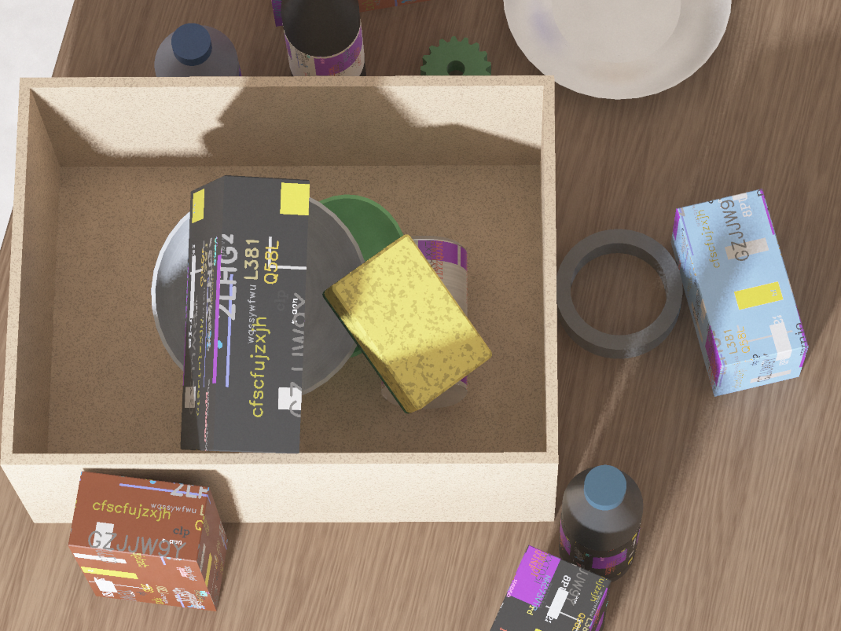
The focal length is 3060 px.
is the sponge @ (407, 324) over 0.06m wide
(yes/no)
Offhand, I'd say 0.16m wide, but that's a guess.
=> Yes.
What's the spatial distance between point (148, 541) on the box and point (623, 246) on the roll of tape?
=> 0.47m.
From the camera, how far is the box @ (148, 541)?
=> 2.18m.
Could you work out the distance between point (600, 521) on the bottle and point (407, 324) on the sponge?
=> 0.21m.
